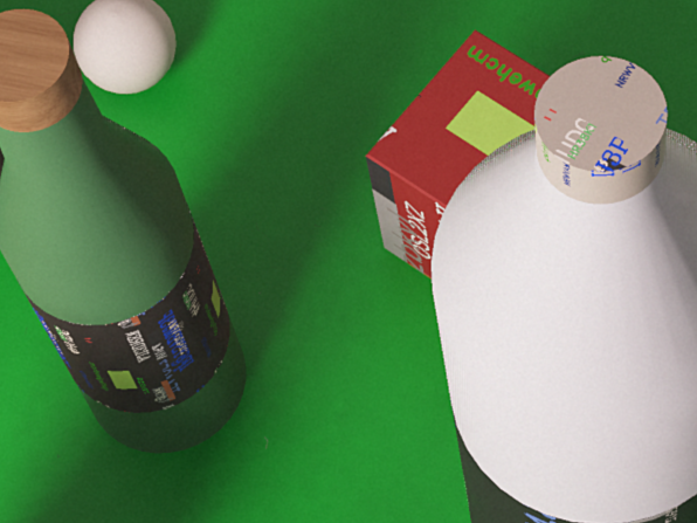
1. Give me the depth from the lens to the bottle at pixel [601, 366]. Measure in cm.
around 52.6 centimeters
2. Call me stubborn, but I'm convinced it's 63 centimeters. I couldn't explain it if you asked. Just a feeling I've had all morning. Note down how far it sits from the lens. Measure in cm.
around 52.6 centimeters
